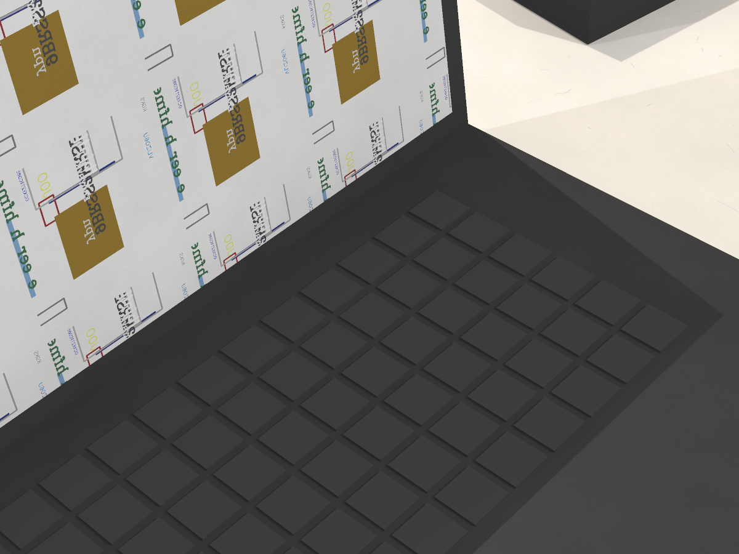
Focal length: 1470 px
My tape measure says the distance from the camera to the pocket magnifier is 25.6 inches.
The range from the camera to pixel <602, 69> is 24.7 inches.
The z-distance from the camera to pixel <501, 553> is 16.8 inches.
